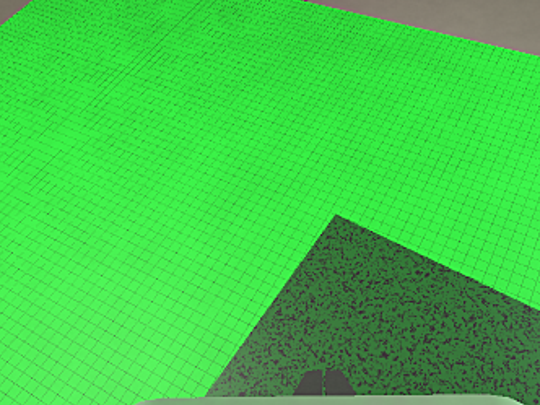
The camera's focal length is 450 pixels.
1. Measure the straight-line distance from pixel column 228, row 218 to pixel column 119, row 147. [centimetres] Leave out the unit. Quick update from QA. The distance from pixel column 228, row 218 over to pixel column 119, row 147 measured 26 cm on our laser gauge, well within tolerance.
26
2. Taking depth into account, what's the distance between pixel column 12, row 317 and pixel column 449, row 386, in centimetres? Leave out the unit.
59.5
